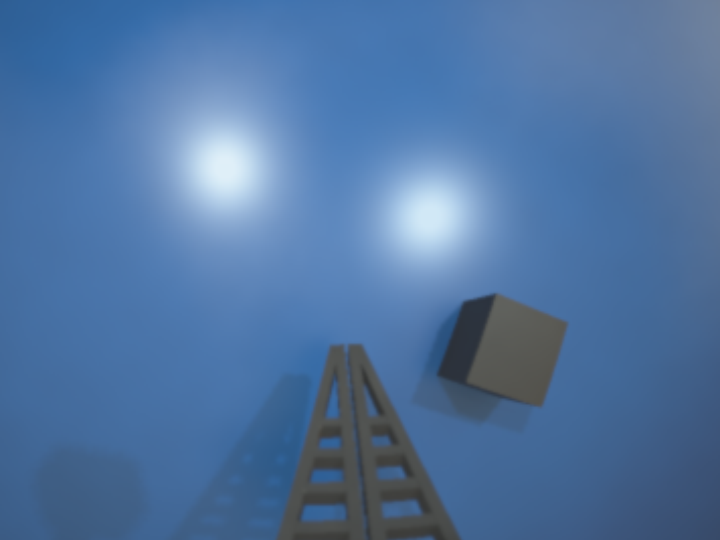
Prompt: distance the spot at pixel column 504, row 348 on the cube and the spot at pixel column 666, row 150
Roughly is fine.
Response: 6 inches.

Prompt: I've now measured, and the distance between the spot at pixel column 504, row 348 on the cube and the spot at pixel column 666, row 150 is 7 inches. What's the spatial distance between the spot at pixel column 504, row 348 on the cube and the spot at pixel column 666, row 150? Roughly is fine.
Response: 7 inches.

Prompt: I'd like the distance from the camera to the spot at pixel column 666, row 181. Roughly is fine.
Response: 9 inches.

